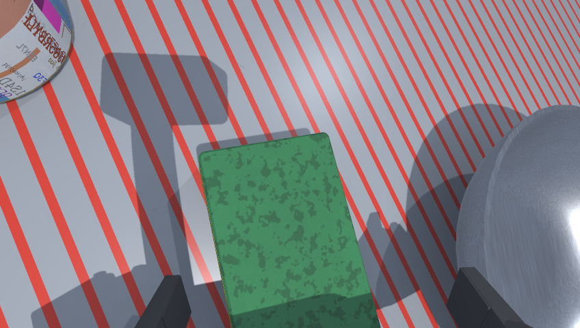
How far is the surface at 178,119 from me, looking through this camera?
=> Around 13.9 centimeters
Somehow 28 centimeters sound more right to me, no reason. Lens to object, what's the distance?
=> Around 13.9 centimeters
